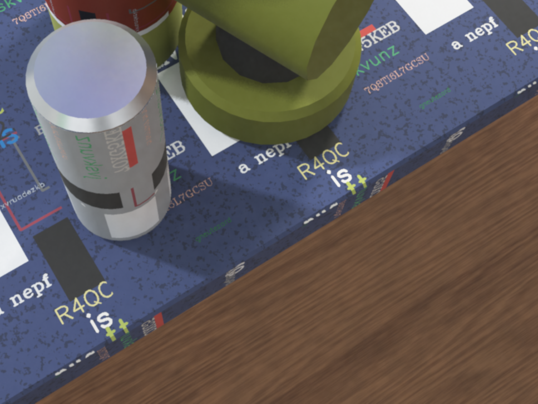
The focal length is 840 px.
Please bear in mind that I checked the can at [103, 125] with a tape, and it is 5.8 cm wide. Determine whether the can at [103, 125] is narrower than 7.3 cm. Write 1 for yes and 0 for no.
1
